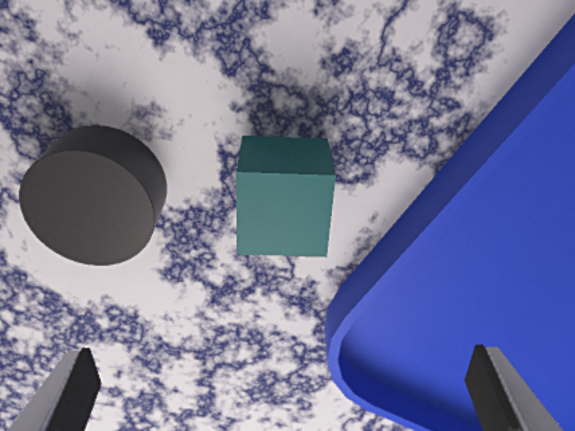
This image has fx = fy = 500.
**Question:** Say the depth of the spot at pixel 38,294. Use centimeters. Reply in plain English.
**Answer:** The camera sees the spot at pixel 38,294 at a depth of 27 centimeters.

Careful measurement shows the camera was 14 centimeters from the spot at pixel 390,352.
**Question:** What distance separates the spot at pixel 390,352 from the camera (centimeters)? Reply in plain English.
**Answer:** In camera coordinates, the spot at pixel 390,352 has a depth of 14 centimeters.

